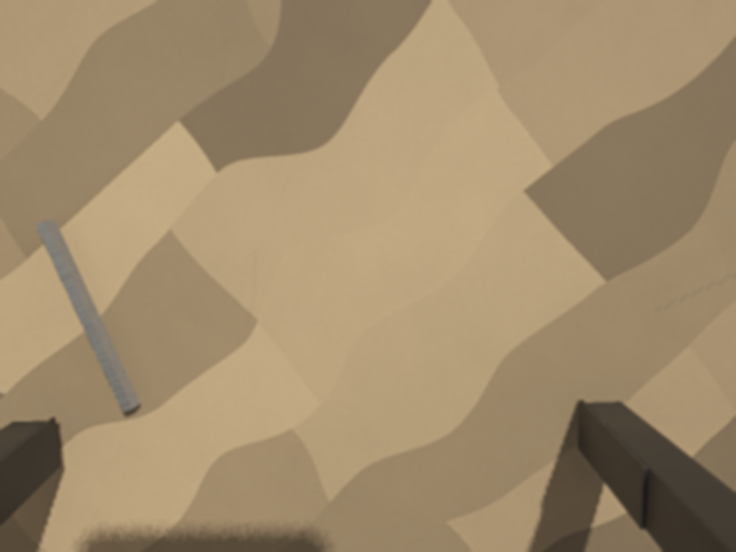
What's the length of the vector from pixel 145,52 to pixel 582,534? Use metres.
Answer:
0.128
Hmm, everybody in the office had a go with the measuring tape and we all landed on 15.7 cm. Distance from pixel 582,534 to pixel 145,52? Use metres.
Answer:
0.157
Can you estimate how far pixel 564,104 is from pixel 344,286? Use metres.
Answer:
0.066
